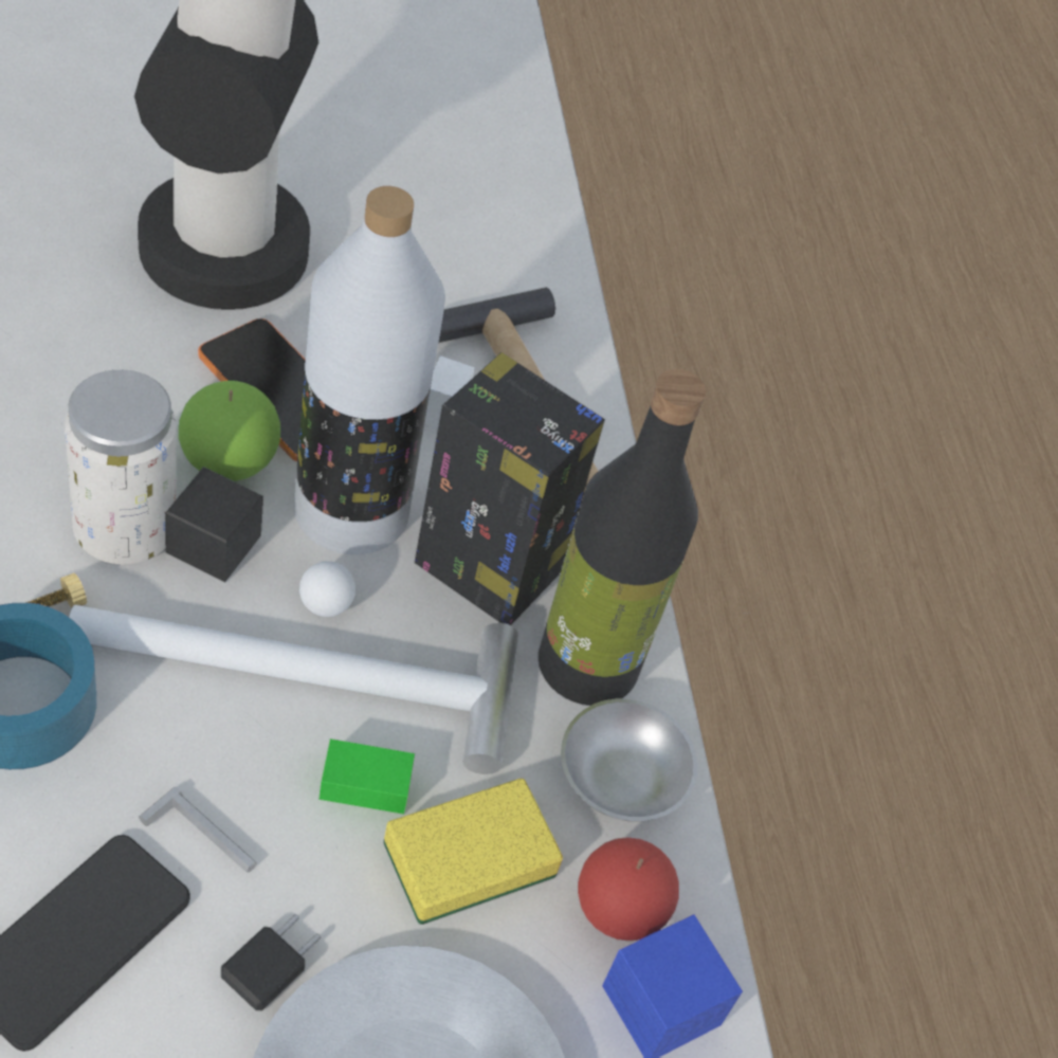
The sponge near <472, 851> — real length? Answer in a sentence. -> The span of the sponge near <472, 851> along its longest direction is 10.5 centimetres.
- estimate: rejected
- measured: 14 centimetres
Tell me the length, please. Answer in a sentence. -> The longest visible dimension of the sponge near <472, 851> is 14 centimetres.
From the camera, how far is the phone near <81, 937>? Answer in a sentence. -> Measured from the camera, the phone near <81, 937> is 144.9 centimetres away.
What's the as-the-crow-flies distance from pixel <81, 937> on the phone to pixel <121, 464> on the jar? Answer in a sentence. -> The segment joining pixel <81, 937> on the phone and pixel <121, 464> on the jar has a length of 41.5 centimetres.
